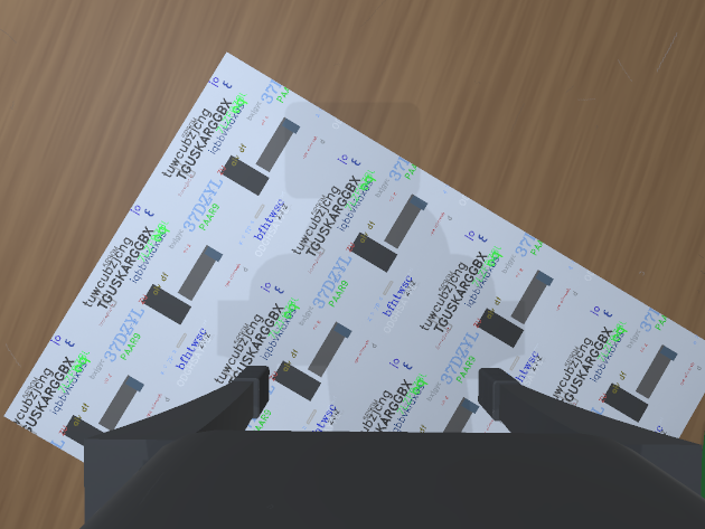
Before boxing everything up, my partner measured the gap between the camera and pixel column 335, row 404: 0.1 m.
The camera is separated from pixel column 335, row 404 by 0.1 m.
